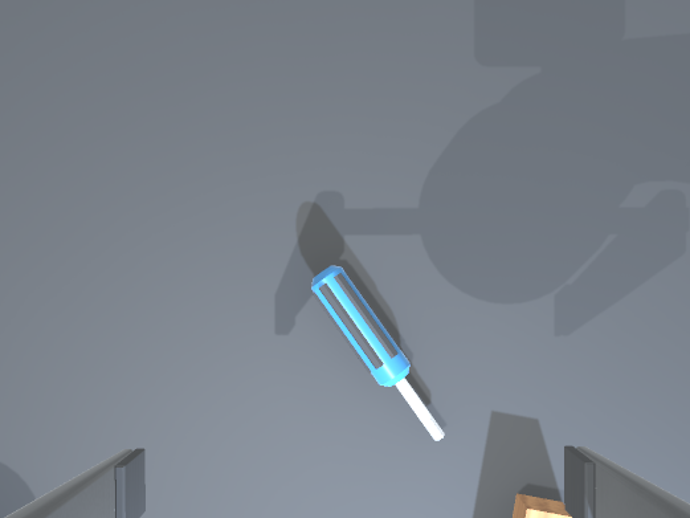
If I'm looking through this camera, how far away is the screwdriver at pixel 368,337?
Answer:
27.1cm
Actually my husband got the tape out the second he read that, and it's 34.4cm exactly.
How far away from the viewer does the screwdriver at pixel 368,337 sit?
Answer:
34.4cm
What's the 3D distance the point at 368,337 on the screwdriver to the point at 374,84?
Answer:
14.4cm
